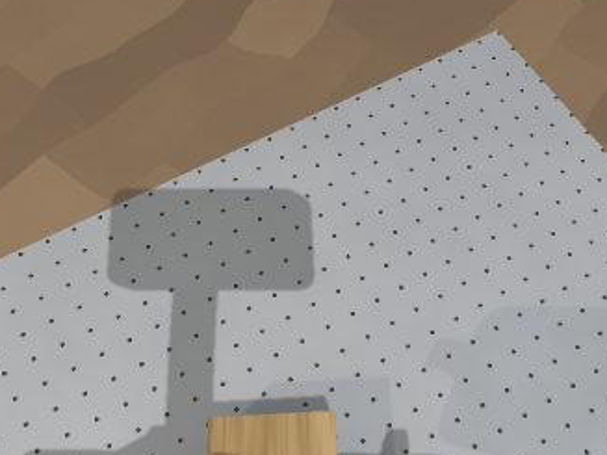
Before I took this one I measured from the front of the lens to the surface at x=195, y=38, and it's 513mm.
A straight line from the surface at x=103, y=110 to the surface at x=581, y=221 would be 313mm long.
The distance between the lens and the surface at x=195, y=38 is 513mm.
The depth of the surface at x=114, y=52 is 509mm.
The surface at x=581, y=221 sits 422mm from the camera.
